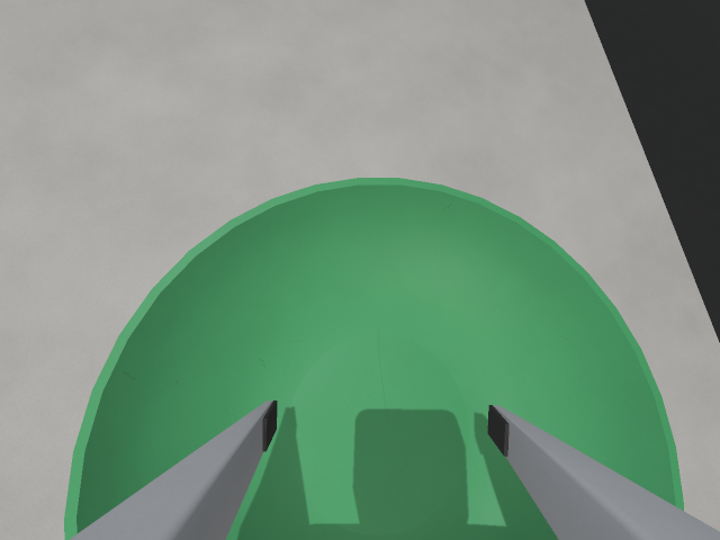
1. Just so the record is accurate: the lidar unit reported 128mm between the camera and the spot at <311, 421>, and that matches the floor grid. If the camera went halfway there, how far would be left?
64mm
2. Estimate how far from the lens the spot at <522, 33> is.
201mm
